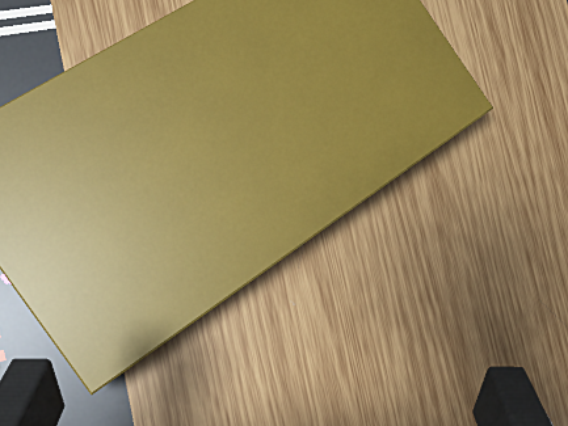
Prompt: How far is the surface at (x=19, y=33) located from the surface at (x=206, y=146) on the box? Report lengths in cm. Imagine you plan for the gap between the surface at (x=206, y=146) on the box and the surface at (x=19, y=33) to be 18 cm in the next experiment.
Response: roughly 9.3 centimetres

